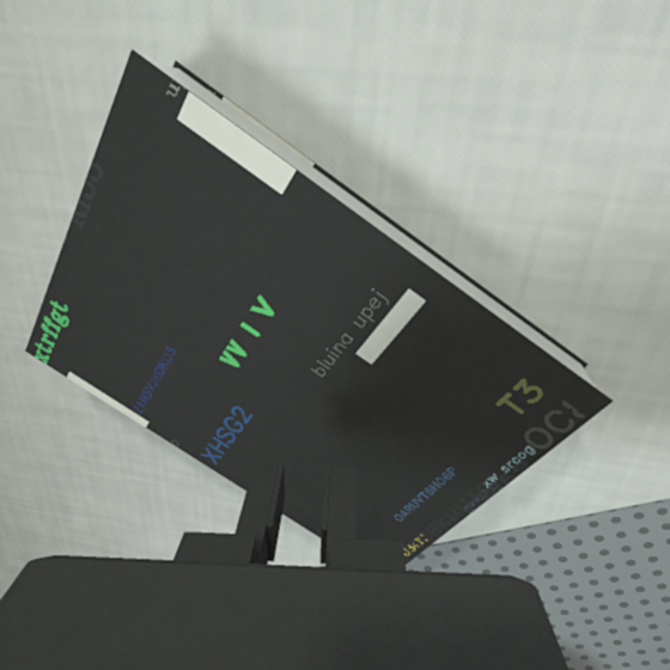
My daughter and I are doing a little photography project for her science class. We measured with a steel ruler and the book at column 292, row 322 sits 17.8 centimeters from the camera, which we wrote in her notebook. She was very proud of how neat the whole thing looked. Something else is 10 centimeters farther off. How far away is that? That would be 27.8 centimeters.
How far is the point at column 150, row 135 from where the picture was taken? 15.7 centimeters.
